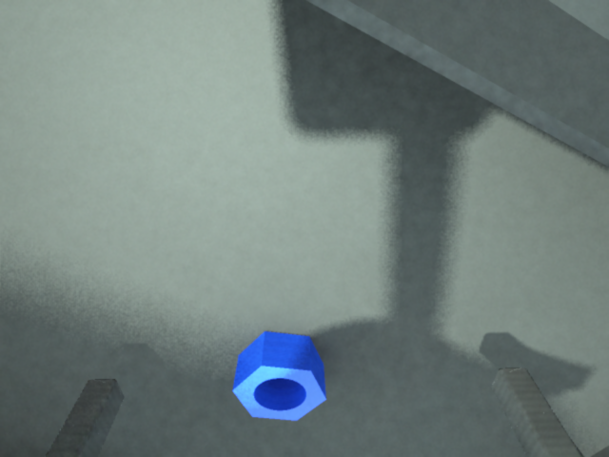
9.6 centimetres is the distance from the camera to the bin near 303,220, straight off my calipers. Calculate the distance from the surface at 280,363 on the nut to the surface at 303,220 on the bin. Approx. 4.4 centimetres.
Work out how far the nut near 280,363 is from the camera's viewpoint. Approx. 10.7 centimetres.
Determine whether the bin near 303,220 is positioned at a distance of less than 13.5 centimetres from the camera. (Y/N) Y.
